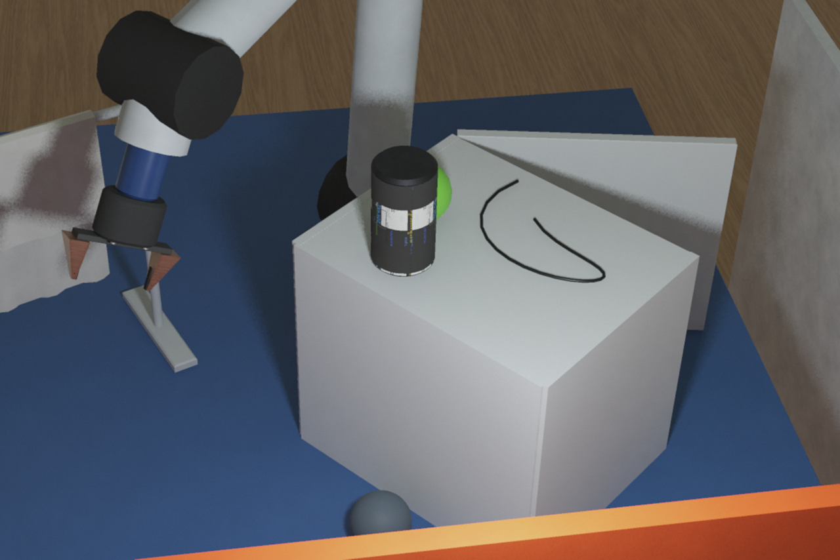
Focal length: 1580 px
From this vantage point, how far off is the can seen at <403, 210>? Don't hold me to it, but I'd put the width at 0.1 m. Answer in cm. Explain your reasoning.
Actual size ≈ 6.4 cm
Endpoints: (371, 211), (436, 211)
Size in pixels = 436 - 371 = 65 px
Distance = focal length * actual size / size in pixels = 1580 * 6.4 / 65 = 155.6 cm
